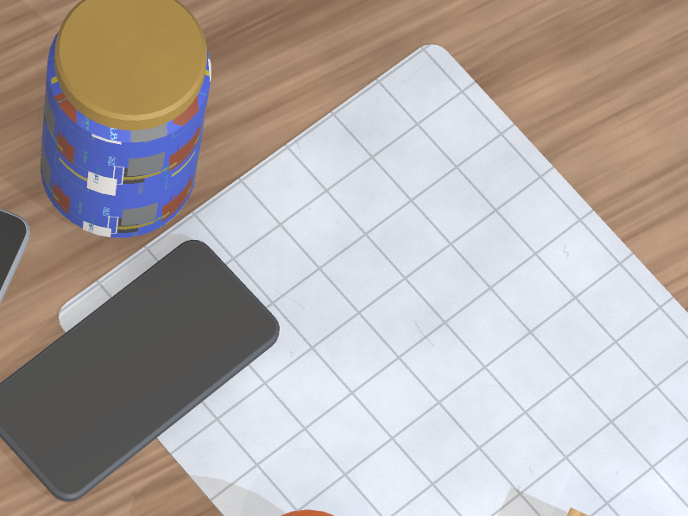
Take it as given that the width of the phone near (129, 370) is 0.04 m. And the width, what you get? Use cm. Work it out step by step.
True size = 4.0 cm (your figure)
So the width is 4.0 cm.
